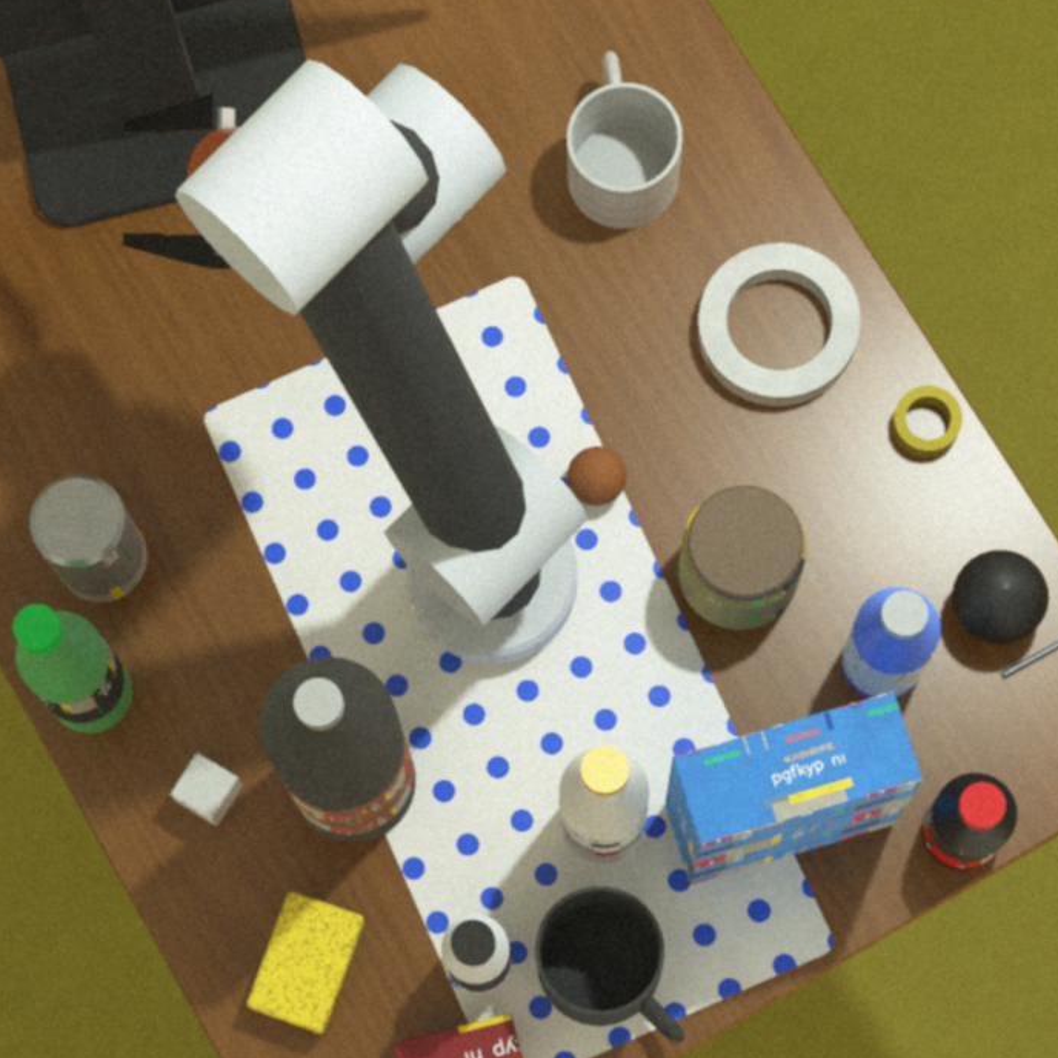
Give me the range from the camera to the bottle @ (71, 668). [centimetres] approx. 210 cm
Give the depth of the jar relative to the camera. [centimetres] approx. 216 cm
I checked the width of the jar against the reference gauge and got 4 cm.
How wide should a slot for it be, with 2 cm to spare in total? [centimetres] 6 cm
